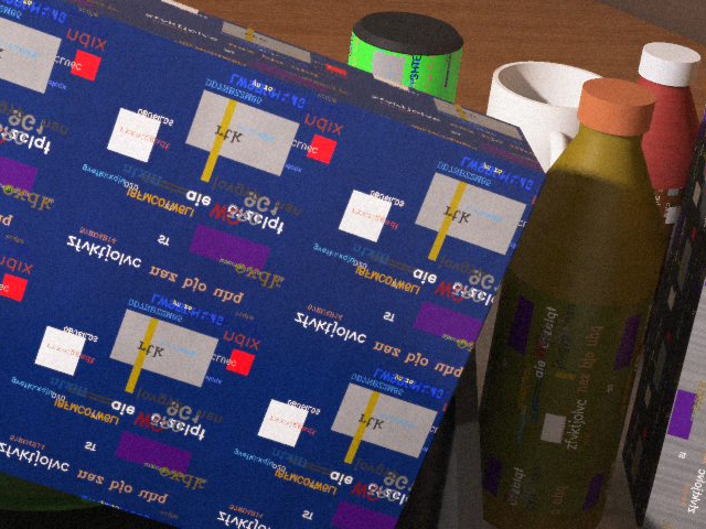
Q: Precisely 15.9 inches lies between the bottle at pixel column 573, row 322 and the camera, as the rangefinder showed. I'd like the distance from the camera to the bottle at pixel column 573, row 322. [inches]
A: 15.9 inches
